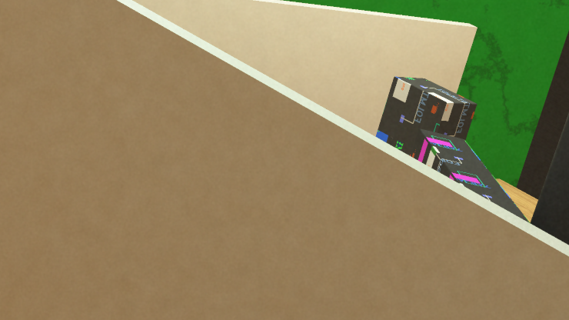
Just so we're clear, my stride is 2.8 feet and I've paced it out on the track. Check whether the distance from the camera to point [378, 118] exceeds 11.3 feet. no
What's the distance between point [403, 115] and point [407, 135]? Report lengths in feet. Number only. 0.1
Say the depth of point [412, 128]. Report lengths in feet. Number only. 7.7
